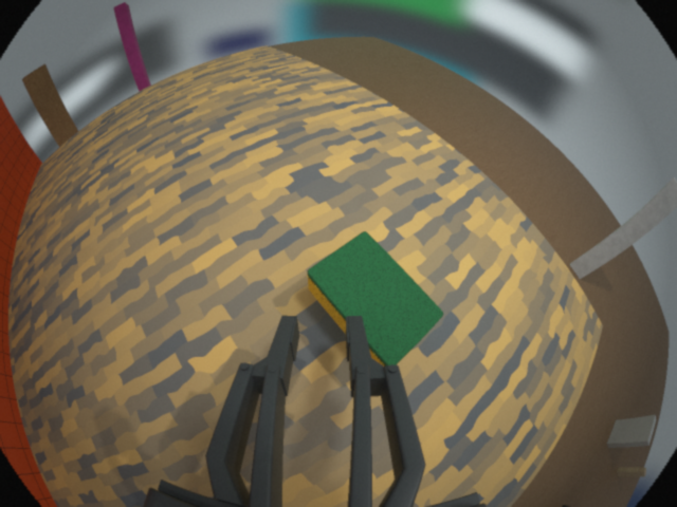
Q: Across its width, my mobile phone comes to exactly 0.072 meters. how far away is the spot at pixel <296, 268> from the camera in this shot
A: Approximately 0.226 meters
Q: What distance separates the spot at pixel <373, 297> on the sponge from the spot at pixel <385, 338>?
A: Approximately 0.032 meters
